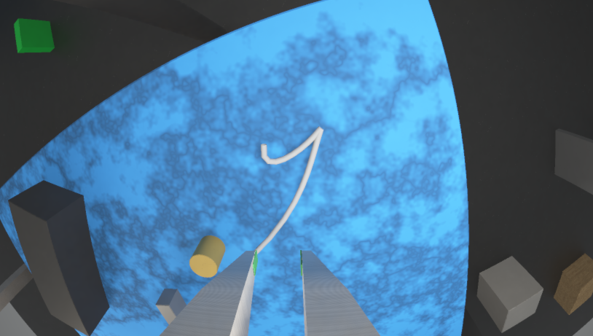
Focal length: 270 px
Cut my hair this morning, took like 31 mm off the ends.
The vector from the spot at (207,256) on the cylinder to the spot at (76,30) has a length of 1555 mm.
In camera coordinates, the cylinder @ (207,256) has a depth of 240 mm.
